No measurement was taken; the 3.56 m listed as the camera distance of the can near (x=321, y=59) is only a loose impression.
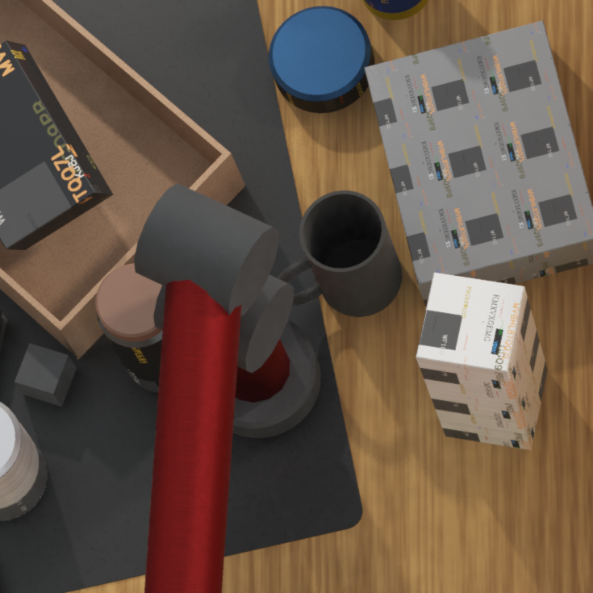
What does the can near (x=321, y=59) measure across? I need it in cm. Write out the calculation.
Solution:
Depth ≈ 326.8 cm
Edges: (274, 78), (369, 40)
Apparent span = √((369 − 274)² + (78 − 40)²) = 102 px
Focal length ≈ 3970 px
Physical span = depth × apparent span / focal length = 326.8 × 102 / 3970 = 8.4 cm
